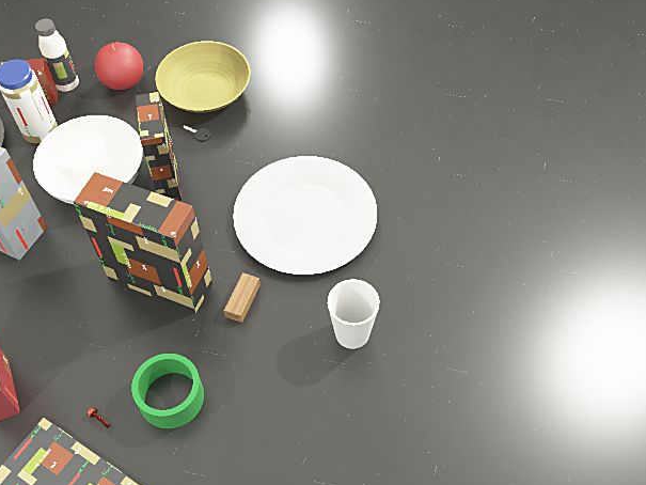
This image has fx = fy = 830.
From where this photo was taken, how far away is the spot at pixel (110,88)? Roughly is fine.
59 inches
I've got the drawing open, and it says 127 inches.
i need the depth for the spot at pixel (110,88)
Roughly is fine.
127 inches
